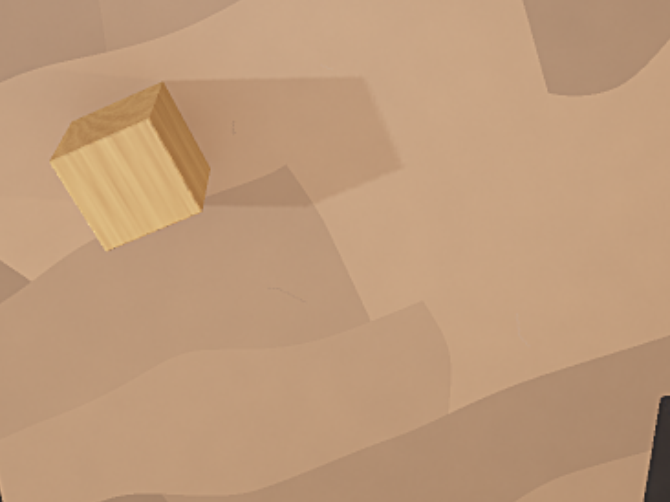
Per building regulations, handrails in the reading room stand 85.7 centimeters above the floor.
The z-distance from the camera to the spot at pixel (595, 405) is 26.1 centimeters.
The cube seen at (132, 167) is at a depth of 19.7 centimeters.
